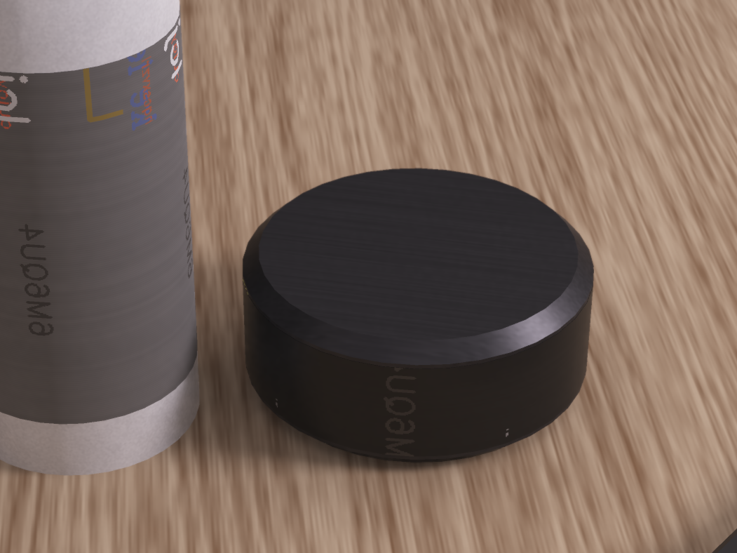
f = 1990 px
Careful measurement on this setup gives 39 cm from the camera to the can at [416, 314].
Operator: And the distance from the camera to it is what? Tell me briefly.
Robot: 39 cm, as you mentioned.
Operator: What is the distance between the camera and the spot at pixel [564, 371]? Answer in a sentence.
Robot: The depth is 40.1 cm.
